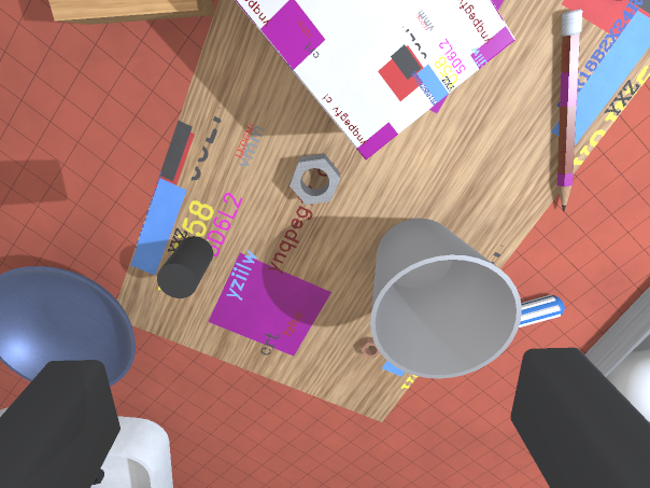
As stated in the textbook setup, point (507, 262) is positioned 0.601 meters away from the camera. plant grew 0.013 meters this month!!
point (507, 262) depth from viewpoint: 0.601 meters.
